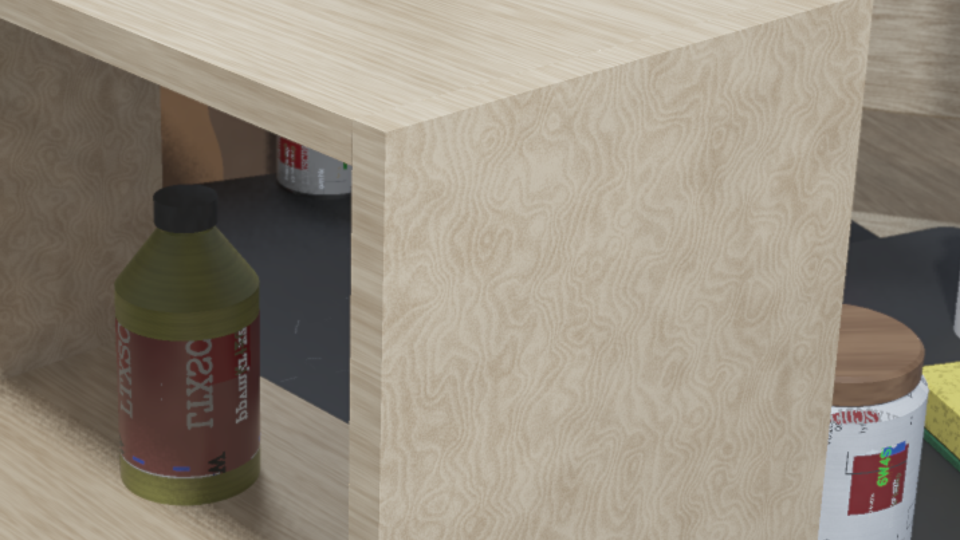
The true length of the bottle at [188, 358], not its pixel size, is 0.154 meters.
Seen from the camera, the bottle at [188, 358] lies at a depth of 0.965 meters.
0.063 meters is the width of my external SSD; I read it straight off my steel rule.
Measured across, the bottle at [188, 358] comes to 0.067 meters.
